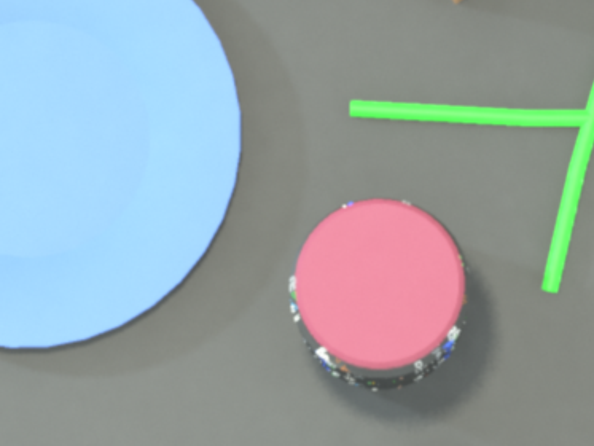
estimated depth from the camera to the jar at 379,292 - 105.7 centimetres.
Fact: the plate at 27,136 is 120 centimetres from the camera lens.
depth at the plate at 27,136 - 120 centimetres.
